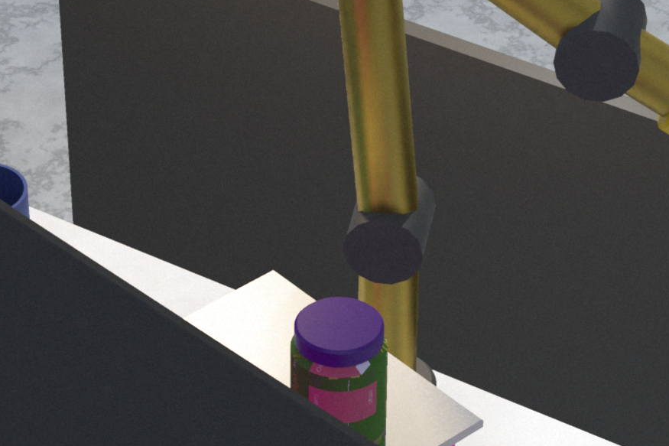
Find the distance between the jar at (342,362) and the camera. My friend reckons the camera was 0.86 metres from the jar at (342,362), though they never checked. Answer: About 1.88 metres
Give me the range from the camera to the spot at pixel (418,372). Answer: About 2.32 metres
